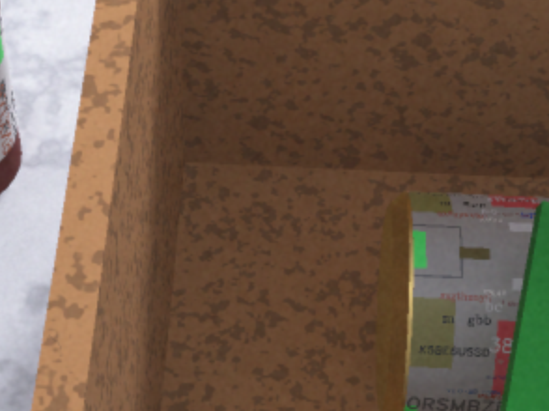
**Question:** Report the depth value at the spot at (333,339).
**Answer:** 18.5 in.

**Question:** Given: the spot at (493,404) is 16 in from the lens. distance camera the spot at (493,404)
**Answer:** That's 16 in.

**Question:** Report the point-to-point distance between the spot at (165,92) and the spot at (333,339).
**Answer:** It comes to 4 in.

